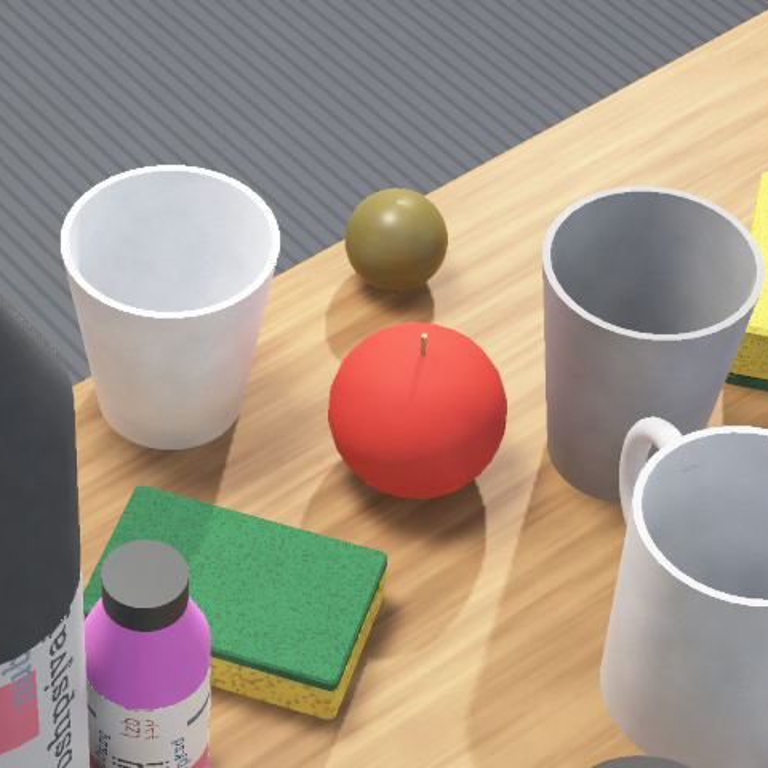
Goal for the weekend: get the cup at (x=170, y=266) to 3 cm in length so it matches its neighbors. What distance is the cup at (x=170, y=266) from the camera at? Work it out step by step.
Physical size ≈ 11.4 cm
Edge pixels: (152, 167), (217, 436)
Apparent size = √((217 − 152)² + (436 − 167)²) = 277 px
Focal length ≈ 2700 px
Distance from the camera = focal length × physical size ÷ apparent size = 2700 × 11.4 ÷ 277 = 111.1 cm
